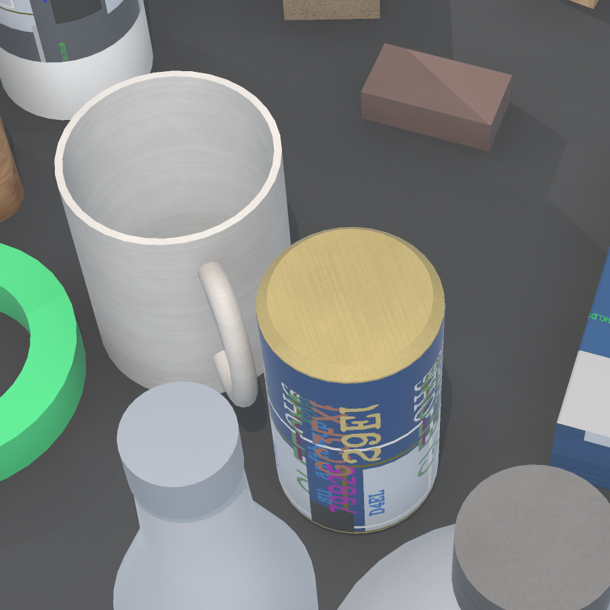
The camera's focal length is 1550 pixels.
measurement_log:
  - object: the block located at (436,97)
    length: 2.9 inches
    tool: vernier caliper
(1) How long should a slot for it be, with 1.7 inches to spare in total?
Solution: It works out to 4.6 inches.
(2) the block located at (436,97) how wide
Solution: 1.7 inches
